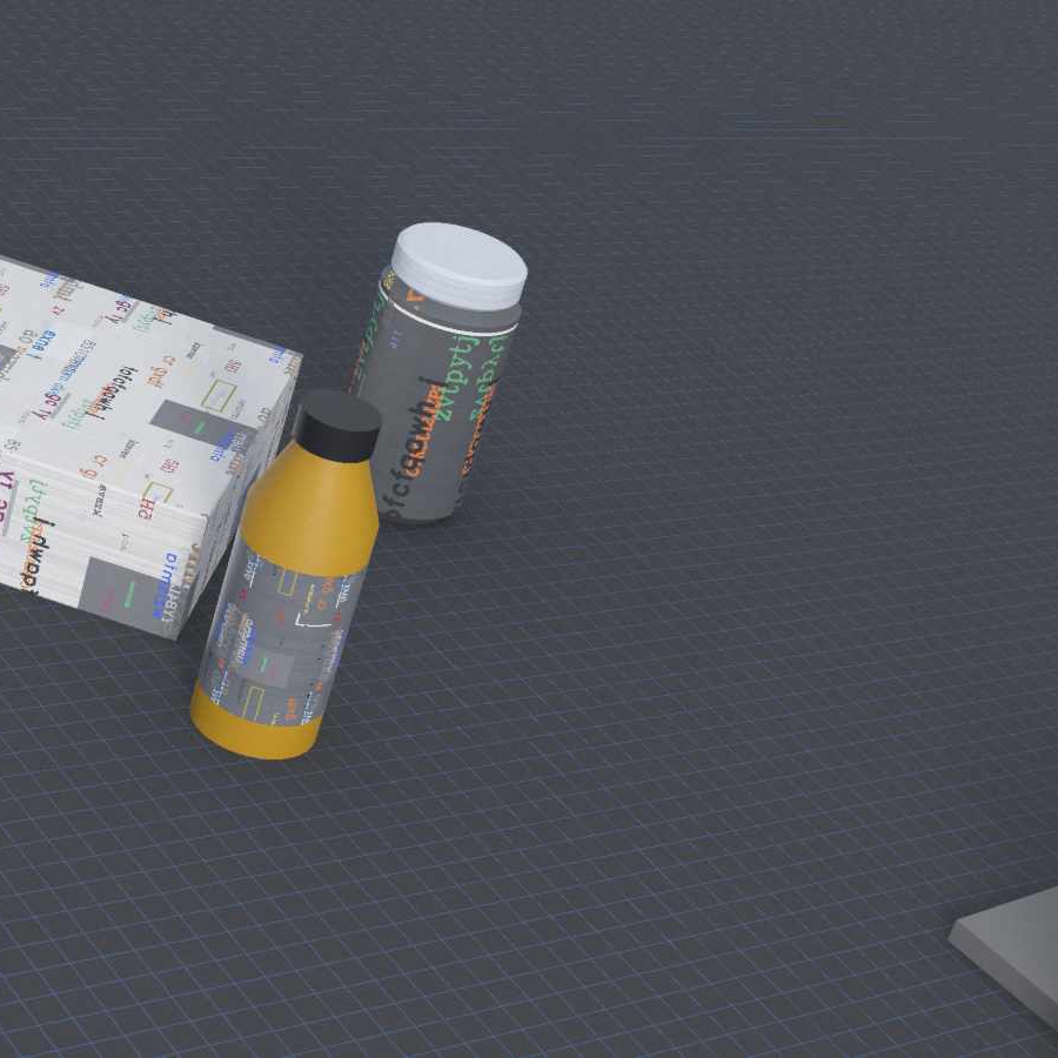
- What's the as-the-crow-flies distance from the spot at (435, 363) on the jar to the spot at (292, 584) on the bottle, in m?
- 0.209m
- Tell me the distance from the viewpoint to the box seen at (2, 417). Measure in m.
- 1.126m
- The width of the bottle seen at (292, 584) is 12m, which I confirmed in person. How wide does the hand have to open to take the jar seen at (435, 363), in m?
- 0.061m
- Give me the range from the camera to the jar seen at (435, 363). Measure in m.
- 1.219m
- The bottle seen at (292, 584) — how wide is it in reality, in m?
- 12m can't be right. It looks like about 0.048m.
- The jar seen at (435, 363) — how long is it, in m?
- 0.13m
